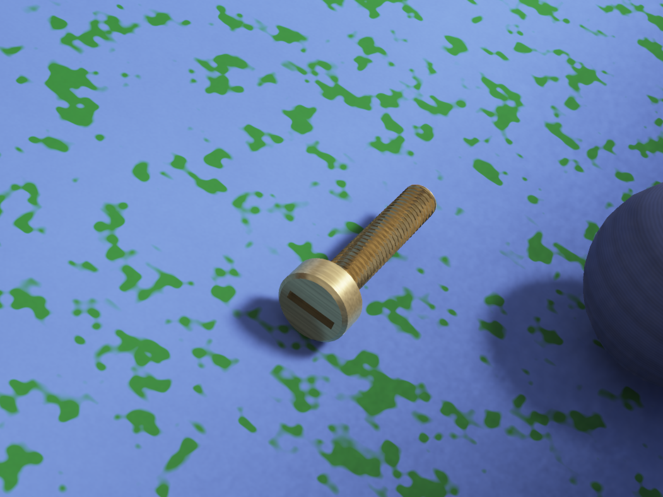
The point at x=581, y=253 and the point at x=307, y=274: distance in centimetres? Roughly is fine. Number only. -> 8
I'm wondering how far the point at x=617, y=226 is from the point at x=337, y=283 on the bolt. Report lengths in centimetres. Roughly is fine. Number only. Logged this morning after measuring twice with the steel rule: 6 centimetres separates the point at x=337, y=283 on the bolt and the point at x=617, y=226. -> 6
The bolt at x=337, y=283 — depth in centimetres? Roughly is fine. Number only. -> 27
